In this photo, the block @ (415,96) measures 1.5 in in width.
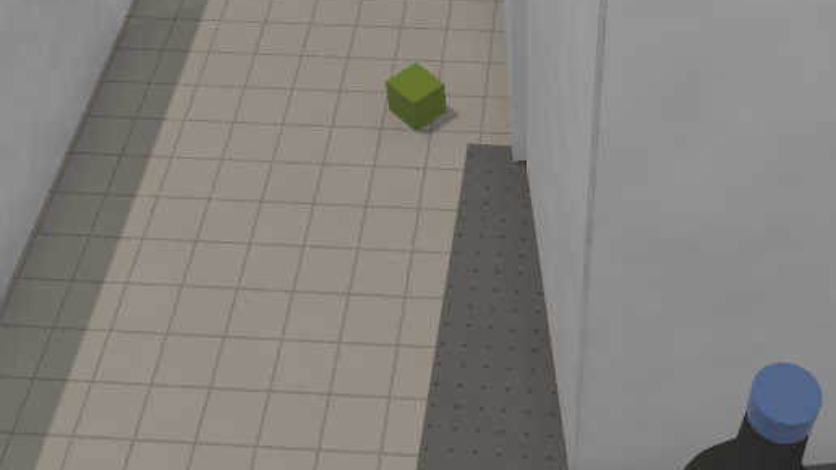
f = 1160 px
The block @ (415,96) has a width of 1.5 in.
